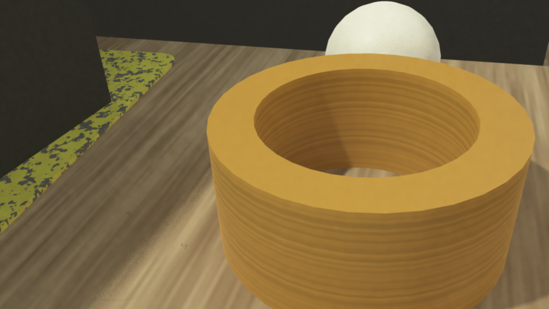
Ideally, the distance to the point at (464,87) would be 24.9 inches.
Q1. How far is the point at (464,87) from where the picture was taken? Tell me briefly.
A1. 7.8 inches or so.

